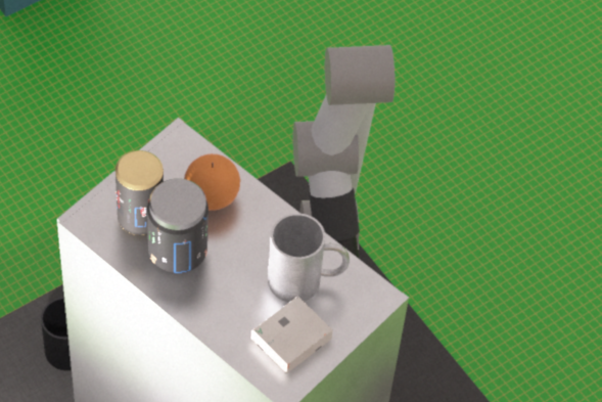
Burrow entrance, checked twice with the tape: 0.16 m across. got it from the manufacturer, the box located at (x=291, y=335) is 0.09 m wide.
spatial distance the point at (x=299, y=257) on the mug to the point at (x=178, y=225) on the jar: 0.17 m.
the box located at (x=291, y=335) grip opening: 0.09 m.
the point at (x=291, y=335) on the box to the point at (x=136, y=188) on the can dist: 0.29 m.
